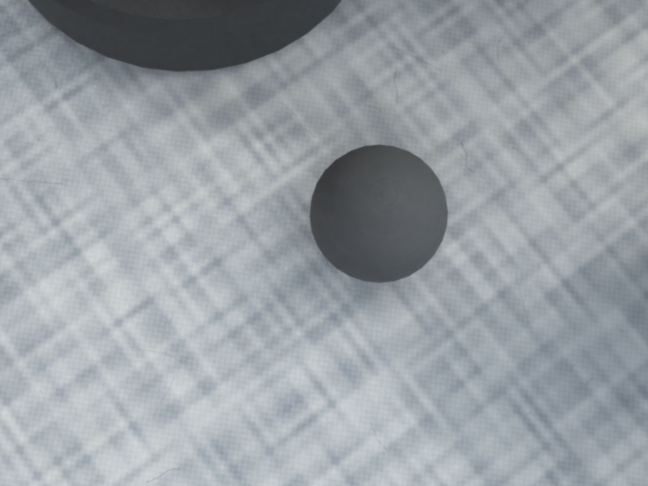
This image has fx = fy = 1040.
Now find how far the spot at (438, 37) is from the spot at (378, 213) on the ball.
9 cm
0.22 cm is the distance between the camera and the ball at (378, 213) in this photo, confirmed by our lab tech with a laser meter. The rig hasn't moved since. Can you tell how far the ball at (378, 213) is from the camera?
That 0.22 cm doesn't fit this picture. I'd estimate 30.3 cm.
